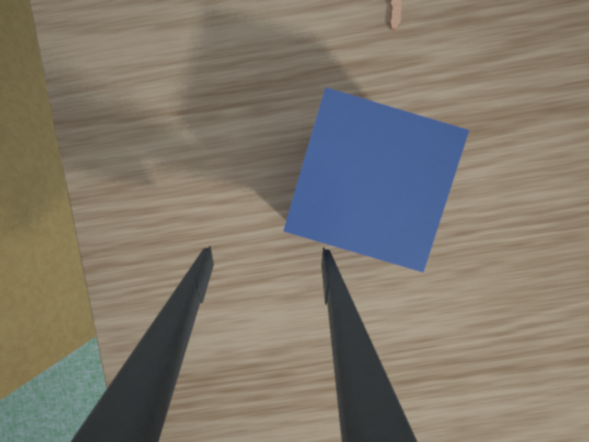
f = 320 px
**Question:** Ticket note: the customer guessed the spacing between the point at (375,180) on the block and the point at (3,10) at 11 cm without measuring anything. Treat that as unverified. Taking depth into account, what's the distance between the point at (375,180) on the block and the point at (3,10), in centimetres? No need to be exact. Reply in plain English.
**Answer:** The Euclidean distance from the point at (375,180) on the block to the point at (3,10) measures 83 cm.

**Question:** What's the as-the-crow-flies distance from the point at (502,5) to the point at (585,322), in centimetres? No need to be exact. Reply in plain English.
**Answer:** Straight-line distance, the point at (502,5) to the point at (585,322): 17 cm.

